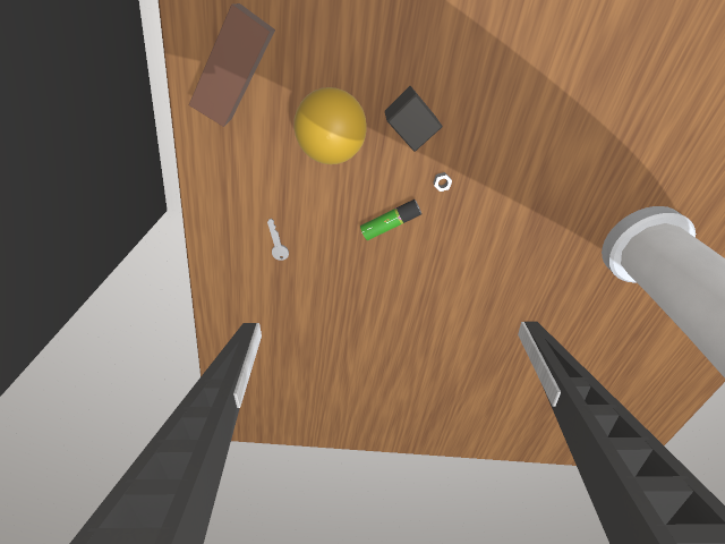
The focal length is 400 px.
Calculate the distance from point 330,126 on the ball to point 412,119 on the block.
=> 7 centimetres
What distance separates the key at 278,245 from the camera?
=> 46 centimetres
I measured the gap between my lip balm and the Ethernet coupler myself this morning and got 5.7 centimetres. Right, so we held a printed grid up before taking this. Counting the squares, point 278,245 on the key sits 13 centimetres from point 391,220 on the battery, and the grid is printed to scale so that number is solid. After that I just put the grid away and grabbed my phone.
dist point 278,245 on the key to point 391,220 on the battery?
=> 13 centimetres
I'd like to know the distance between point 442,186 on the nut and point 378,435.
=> 43 centimetres
